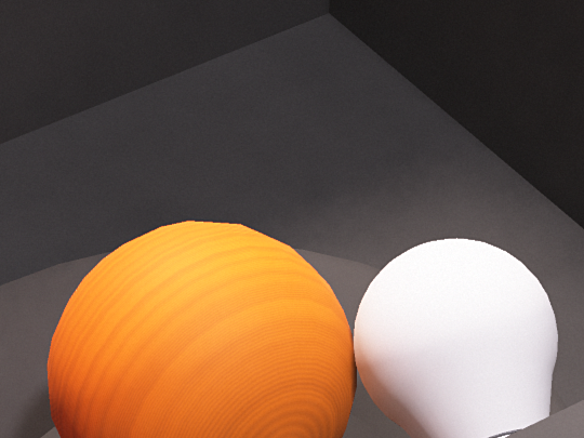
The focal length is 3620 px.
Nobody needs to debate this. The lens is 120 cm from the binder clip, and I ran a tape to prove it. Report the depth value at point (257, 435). roughly 84.5 cm
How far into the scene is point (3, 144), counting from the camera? roughly 101.1 cm
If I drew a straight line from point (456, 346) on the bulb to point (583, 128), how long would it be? roughly 14 cm
